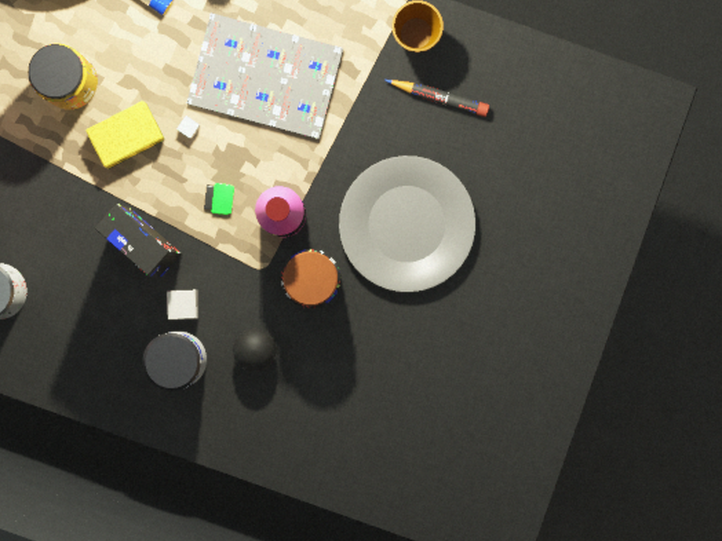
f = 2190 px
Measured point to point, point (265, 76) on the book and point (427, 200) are 1 ft apart.
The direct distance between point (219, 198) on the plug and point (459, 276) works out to 1 ft.
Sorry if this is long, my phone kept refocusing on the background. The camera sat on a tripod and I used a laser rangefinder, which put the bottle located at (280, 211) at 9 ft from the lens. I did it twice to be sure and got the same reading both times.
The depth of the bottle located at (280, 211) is 9 ft.
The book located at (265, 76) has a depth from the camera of 10 ft.
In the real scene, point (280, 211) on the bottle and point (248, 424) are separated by 1 ft, point to point.
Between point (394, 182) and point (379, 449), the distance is 1 ft.
